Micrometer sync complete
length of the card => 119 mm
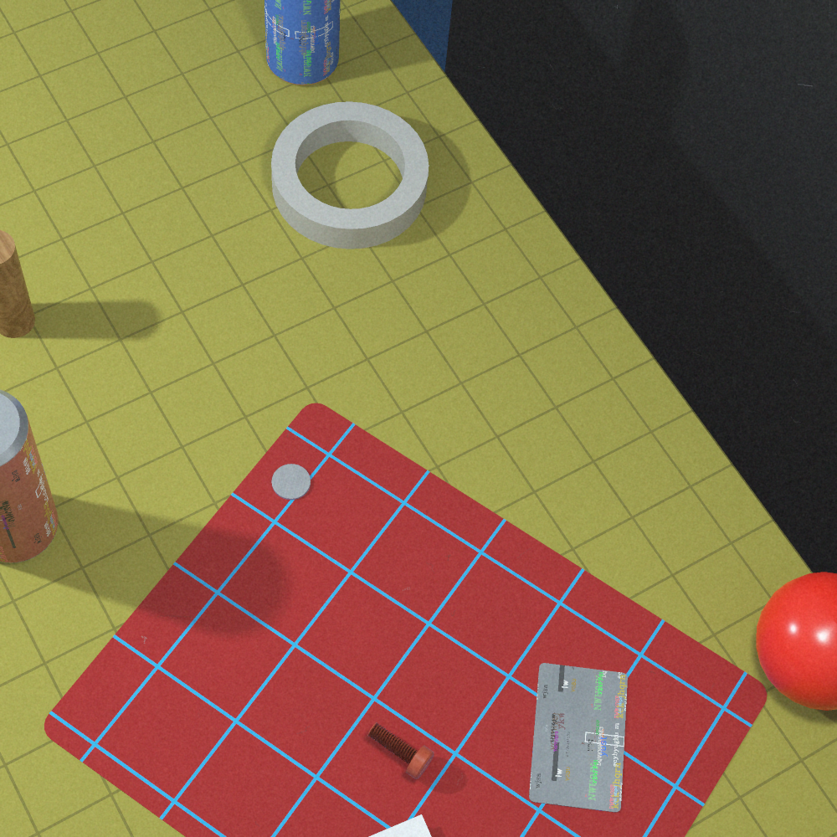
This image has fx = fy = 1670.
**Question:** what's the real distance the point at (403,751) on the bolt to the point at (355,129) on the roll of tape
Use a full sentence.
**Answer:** Taking depth into account, the point at (403,751) on the bolt and the point at (355,129) on the roll of tape are 630 mm apart.

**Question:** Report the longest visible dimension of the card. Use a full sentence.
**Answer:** The span of the card along its longest direction is 119 mm.

